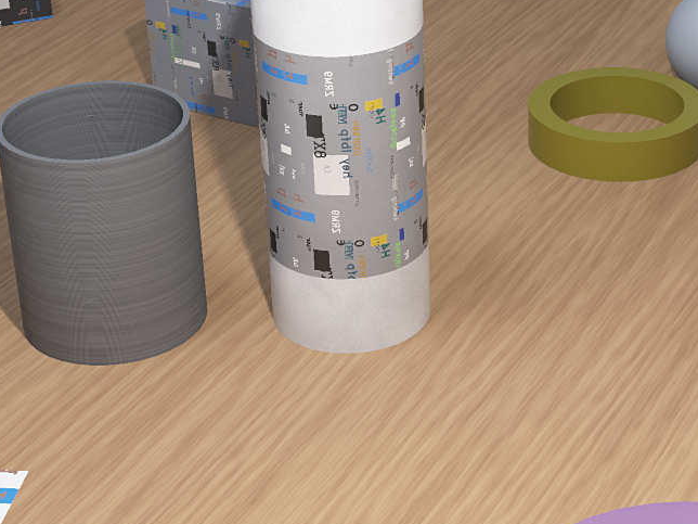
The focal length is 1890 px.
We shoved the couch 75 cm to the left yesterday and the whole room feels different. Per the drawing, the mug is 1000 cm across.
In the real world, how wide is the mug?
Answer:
I think there's been a mix-up: it looks like 8.5 cm, not 1000 cm.
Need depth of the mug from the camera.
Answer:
84 cm
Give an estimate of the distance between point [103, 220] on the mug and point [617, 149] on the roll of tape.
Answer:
30.5 cm
